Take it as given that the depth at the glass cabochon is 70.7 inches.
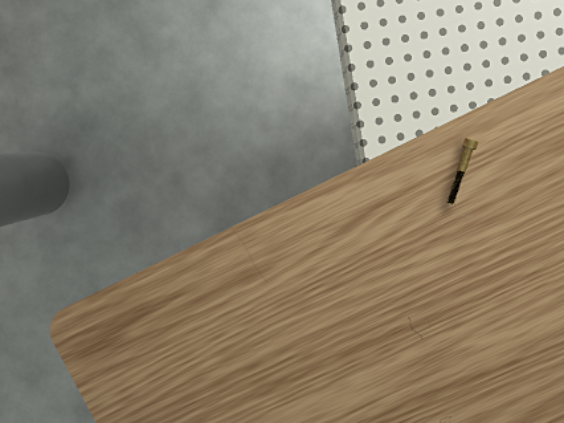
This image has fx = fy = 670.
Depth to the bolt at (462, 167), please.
about 11.5 inches
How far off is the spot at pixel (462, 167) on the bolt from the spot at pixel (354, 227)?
about 2.1 inches
